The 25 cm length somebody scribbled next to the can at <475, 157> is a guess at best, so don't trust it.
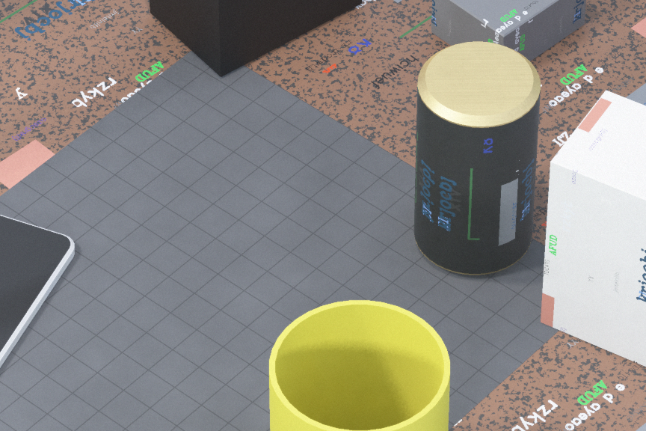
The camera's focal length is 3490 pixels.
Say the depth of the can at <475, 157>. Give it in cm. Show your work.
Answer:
Actual span ≈ 13.3 cm
Edges: (473, 274), (480, 42)
Span in pixels = √((480 - 473)² + (274 - 42)²) = 232 px
Depth = focal length · actual span / span in pixels = 3490 · 13.3 / 232 = 200.1 cm
